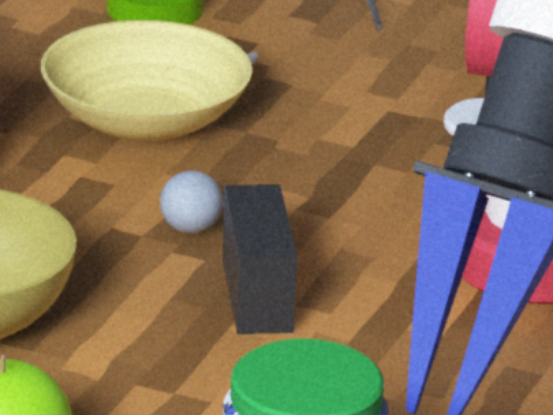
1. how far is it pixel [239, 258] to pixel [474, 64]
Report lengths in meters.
roughly 0.18 m
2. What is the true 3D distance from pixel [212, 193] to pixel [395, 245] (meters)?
About 0.12 m apart.
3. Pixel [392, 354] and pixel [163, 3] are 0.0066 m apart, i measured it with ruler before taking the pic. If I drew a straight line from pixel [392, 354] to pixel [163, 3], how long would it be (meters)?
That 0.0066 m doesn't fit this picture. I'd estimate 0.46 m.
